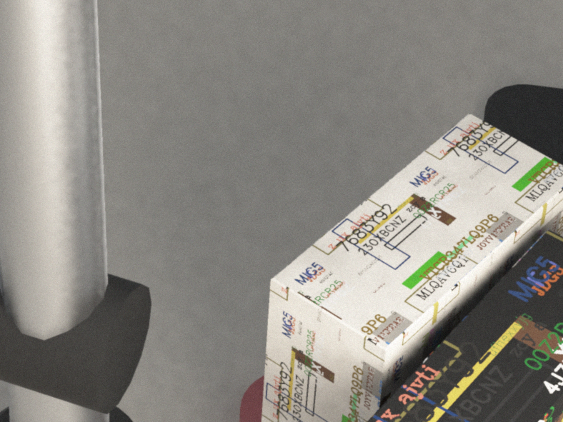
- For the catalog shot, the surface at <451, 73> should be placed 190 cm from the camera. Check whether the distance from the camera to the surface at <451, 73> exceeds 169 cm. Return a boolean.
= false
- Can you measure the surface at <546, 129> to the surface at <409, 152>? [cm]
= 8.4
